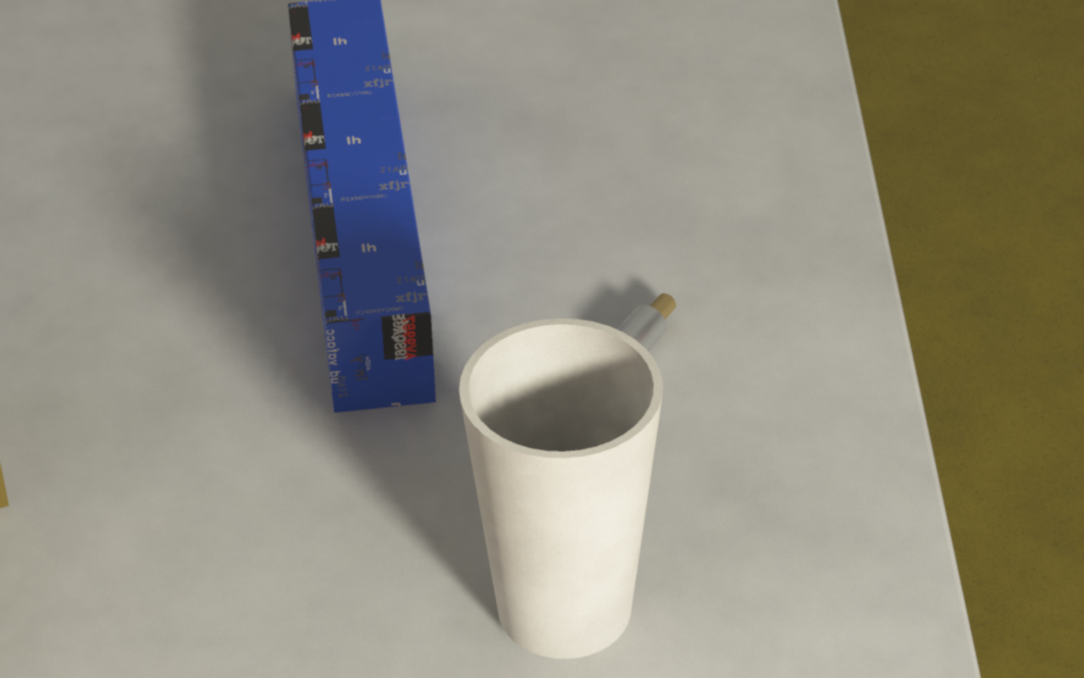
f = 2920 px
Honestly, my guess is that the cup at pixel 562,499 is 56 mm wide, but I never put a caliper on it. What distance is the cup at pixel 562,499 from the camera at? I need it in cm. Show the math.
Real size: about 5.8 cm
Endpoints: (474, 475), (646, 500)
Apparent size = sqrt((646 - 474)^2 + (500 - 475)^2) = 174 px
Distance from the camera = focal length * real size / apparent size = 2920 * 5.8 / 174 = 97.3 cm
